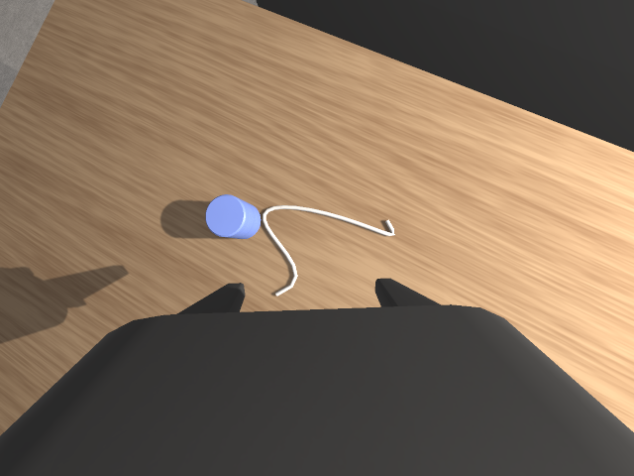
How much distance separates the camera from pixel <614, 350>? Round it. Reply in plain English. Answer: I'd estimate 9in.
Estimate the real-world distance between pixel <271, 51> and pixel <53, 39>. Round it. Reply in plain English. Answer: It's about 13in.
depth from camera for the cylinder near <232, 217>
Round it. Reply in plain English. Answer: About 10in.
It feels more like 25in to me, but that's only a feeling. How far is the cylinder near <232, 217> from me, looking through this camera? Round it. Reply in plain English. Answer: 10in or so.
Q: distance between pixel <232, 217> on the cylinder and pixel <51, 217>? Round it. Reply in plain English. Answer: It comes to 11in.
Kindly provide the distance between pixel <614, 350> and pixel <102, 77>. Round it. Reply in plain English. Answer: Close to 27in.
